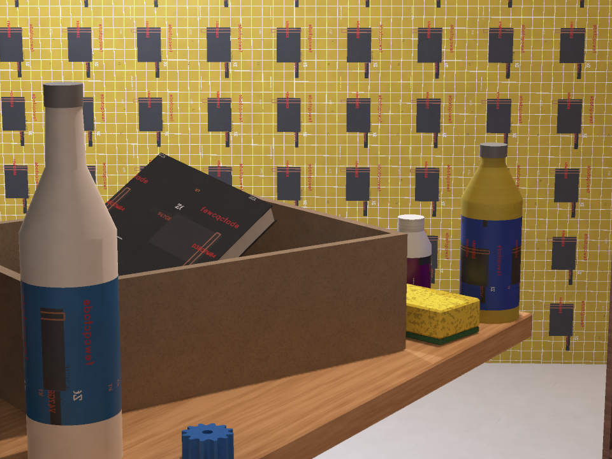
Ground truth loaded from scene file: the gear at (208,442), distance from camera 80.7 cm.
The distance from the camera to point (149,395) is 91.4 cm.
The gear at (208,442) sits 80.7 cm from the camera.
